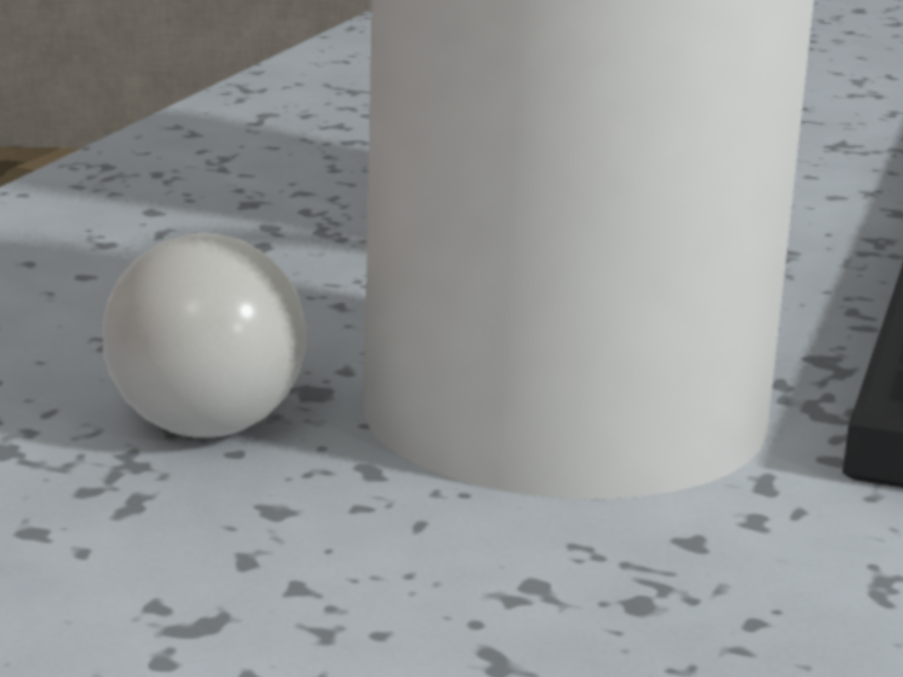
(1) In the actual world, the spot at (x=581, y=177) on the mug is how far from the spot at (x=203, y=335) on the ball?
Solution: About 7.5 centimetres.
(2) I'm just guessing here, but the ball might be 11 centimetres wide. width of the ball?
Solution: 3.9 centimetres
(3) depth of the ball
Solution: Looks like 36.2 centimetres.
